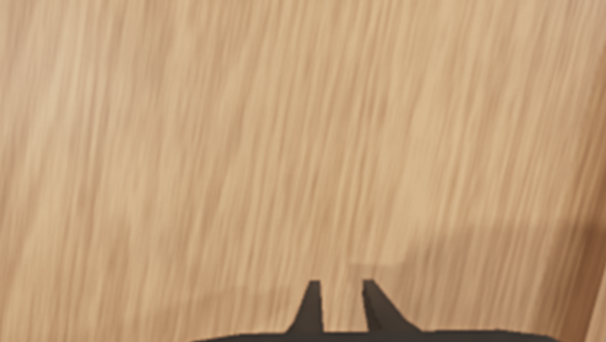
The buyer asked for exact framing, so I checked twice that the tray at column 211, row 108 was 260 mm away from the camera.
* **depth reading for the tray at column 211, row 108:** 260 mm
